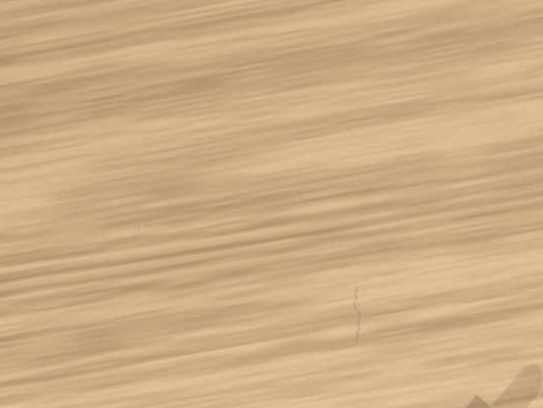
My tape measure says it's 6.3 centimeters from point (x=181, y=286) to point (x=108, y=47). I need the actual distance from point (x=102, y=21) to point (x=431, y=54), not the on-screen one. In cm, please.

8.4 centimeters

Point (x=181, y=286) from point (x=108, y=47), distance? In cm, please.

6.3 centimeters

